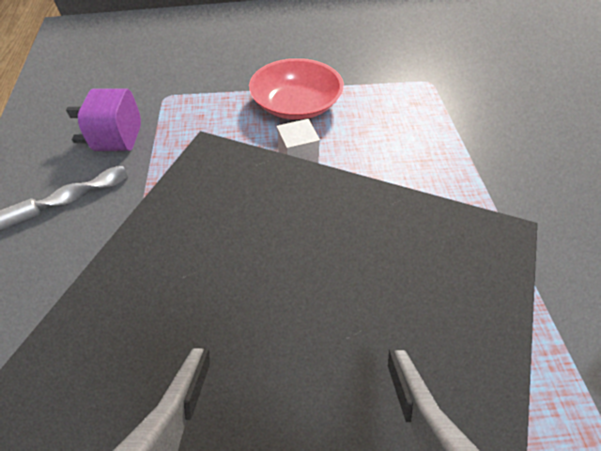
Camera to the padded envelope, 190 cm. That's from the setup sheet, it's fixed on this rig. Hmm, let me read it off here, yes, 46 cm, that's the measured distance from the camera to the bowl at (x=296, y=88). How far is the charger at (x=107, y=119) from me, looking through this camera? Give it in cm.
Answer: 36.9
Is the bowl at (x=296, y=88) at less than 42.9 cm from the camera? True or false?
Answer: false
